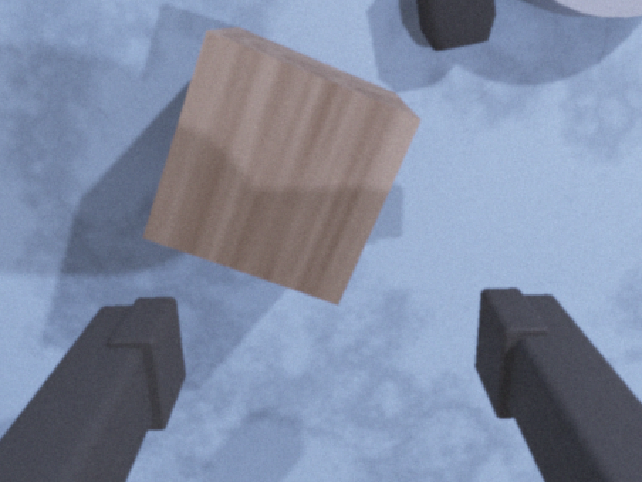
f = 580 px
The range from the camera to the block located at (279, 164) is 12.5 centimeters.
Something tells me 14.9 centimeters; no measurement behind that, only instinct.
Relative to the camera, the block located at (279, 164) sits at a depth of 12.5 centimeters.
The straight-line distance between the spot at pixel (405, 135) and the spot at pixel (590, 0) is 6.2 centimeters.
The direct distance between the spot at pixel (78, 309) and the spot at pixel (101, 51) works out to 8.1 centimeters.
